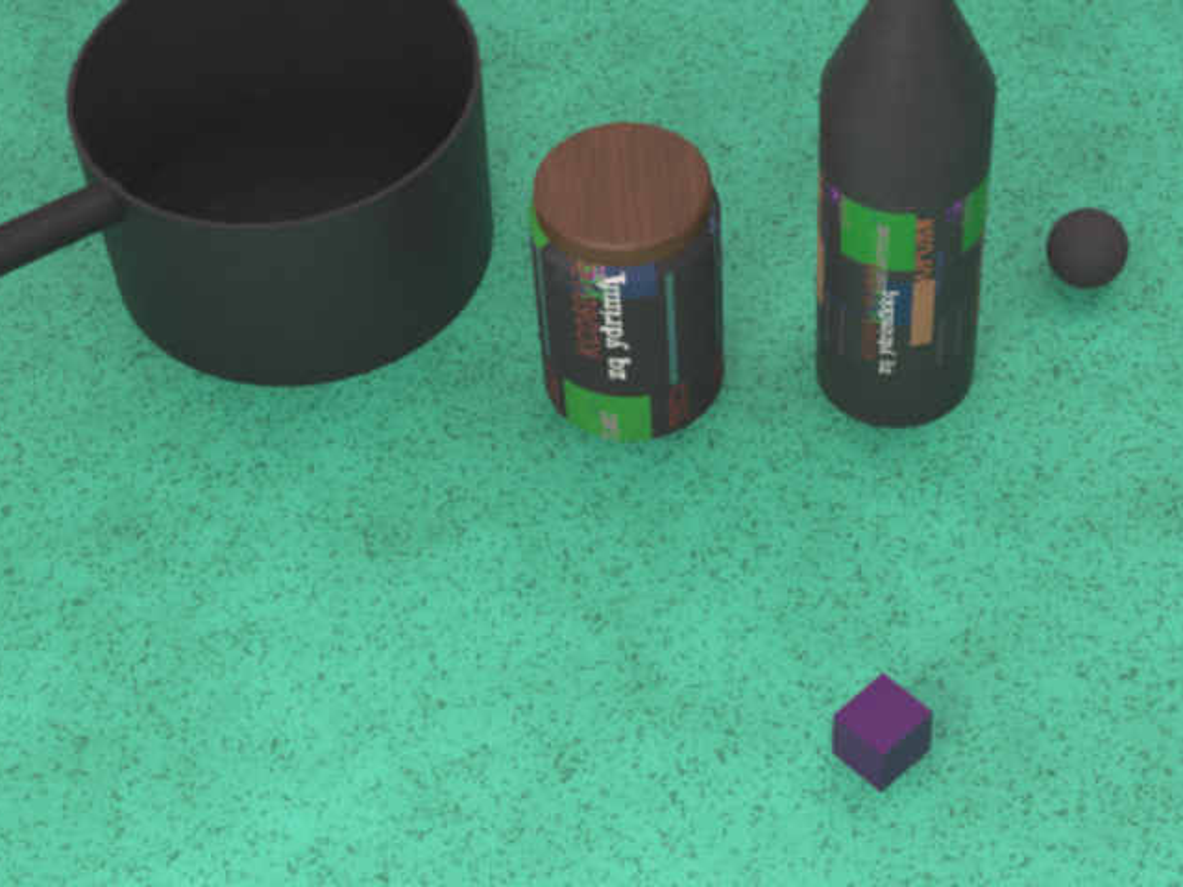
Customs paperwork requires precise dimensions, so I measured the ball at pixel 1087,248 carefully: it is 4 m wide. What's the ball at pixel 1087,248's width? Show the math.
4 m can't be right, so I'll go by the picture.
Depth ~ 135.8 cm
Edges: (1057, 277), (1115, 220)
Apparent size = sqrt((1115 - 1057)**2 + (277 - 220)**2) = 81 px
Focal length ~ 2820 px
Real size = depth * apparent size / focal length = 135.8 * 81 / 2820 = 3.9 cm
